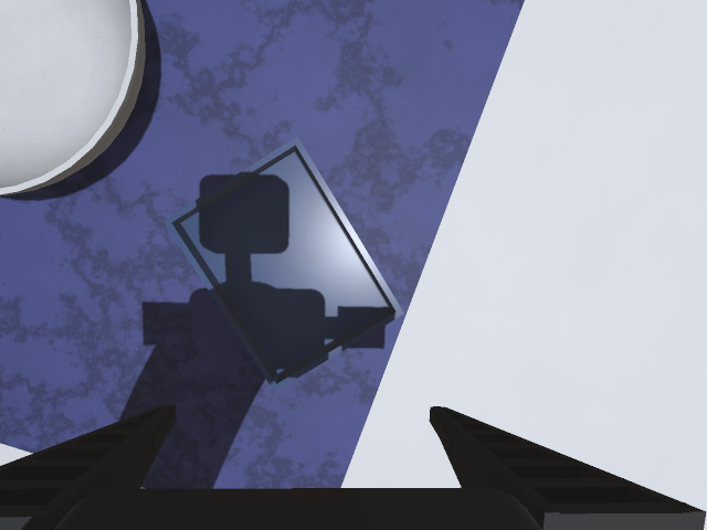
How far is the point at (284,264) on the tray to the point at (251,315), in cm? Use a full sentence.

The direct distance between the point at (284,264) on the tray and the point at (251,315) works out to 4 cm.

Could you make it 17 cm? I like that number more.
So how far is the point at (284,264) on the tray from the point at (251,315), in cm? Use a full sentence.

The Euclidean distance from the point at (284,264) on the tray to the point at (251,315) measures 4 cm.

